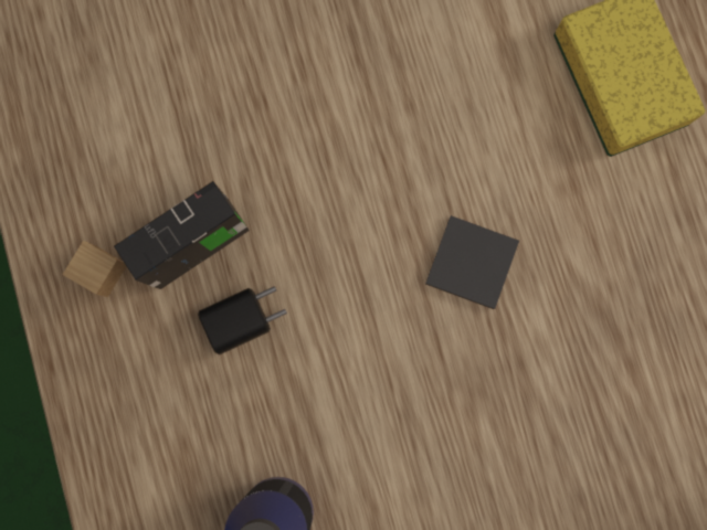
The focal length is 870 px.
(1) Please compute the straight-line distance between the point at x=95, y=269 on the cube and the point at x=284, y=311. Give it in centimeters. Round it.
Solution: Around 14 cm.
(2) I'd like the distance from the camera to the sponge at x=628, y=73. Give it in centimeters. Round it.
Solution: Around 65 cm.
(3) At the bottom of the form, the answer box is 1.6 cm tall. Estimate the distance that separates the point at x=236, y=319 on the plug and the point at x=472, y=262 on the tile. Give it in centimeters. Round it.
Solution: Around 18 cm.
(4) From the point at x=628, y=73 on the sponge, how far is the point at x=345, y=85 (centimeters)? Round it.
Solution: Around 22 cm.
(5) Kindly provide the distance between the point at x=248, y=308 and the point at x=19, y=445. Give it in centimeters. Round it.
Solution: Around 100 cm.
